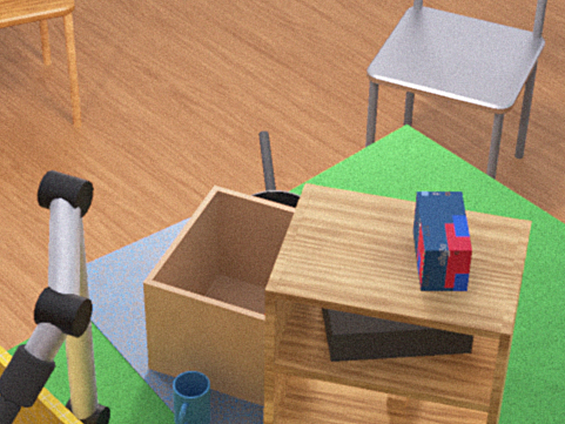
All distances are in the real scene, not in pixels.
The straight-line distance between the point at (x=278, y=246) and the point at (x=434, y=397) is 0.79 m.
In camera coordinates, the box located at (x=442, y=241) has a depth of 2.02 m.
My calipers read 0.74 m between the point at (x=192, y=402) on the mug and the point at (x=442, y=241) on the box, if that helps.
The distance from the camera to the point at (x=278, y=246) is 2.83 m.
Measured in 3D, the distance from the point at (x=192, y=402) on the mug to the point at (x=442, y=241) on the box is 0.74 m.
